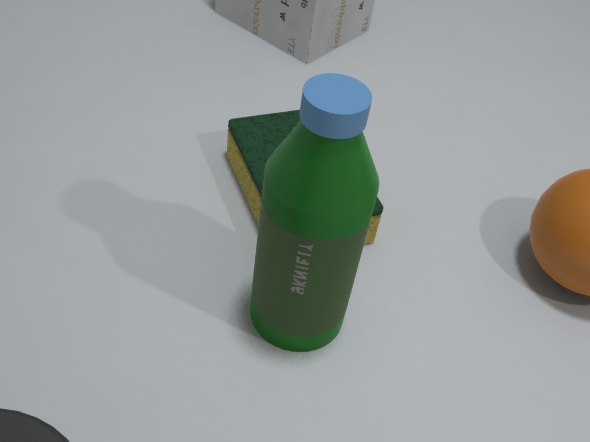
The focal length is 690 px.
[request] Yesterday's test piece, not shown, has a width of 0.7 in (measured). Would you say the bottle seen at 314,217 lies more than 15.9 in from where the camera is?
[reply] no
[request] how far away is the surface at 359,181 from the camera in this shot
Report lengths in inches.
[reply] 12.1
